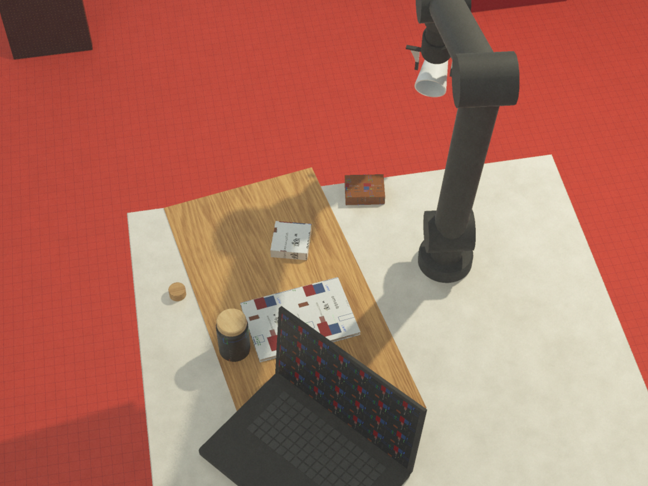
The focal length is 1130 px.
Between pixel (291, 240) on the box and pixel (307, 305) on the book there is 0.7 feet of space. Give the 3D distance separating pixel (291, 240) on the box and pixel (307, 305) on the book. 0.7 feet
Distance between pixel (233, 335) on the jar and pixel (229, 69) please About 7.9 feet
